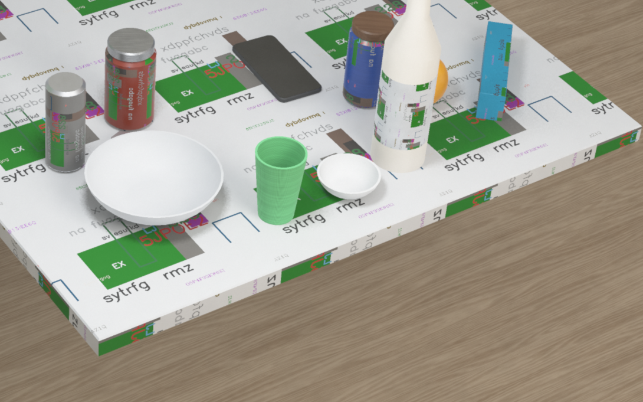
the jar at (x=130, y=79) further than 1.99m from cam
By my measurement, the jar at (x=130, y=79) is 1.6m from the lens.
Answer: Nope
